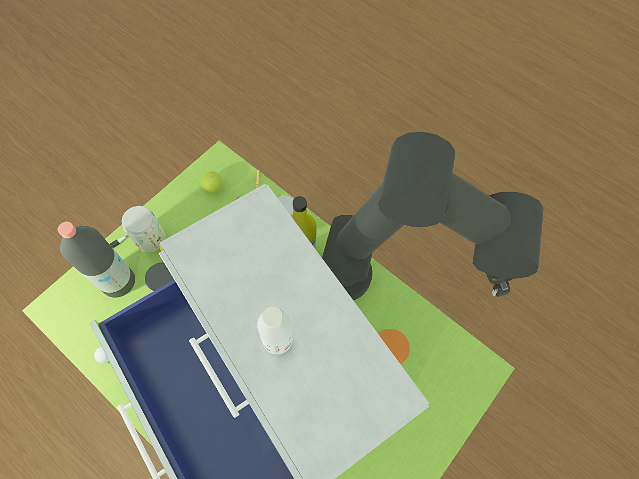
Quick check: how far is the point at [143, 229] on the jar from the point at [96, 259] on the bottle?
about 164 millimeters
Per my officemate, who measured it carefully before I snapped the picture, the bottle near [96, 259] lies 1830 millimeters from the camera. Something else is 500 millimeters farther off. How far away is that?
2330 millimeters
